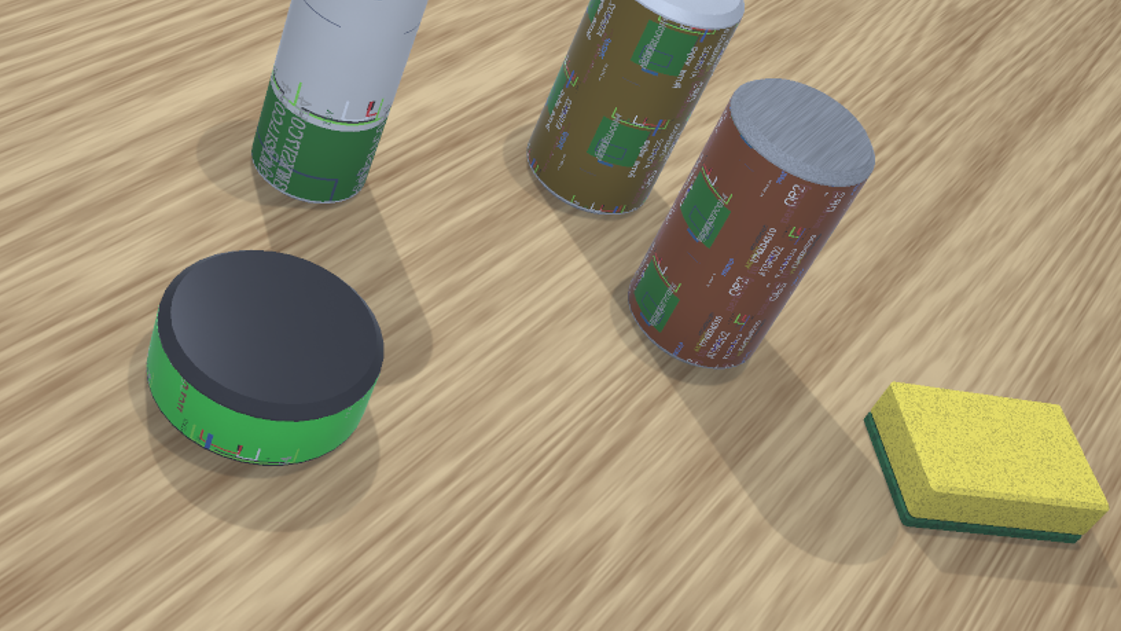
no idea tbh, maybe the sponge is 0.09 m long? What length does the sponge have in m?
My estimate is 0.099 metres.
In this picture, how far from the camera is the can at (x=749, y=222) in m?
The camera is 0.592 metres from the can at (x=749, y=222).
